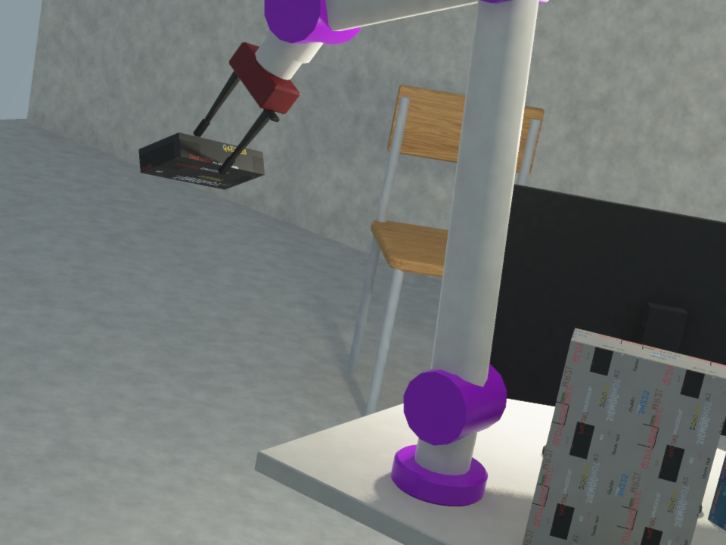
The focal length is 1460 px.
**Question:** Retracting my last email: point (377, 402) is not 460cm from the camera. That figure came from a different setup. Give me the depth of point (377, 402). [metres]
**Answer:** 4.07

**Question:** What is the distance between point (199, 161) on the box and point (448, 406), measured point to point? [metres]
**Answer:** 0.53

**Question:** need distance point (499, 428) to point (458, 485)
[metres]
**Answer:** 0.34

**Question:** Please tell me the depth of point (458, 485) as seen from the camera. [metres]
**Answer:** 1.96

